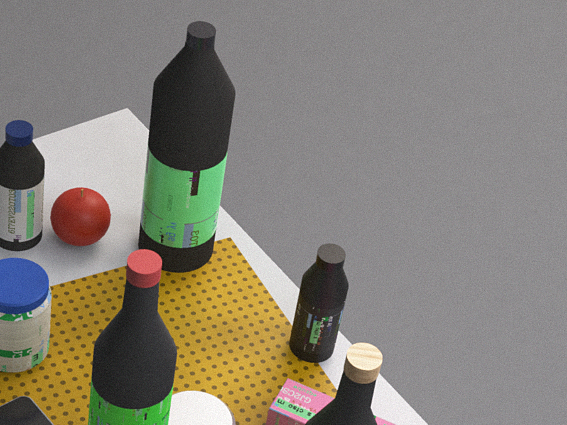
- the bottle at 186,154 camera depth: 1.56 meters
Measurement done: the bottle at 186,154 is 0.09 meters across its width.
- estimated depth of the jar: 1.54 meters
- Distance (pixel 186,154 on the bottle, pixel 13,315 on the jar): 0.26 meters
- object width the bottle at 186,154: 0.09 meters
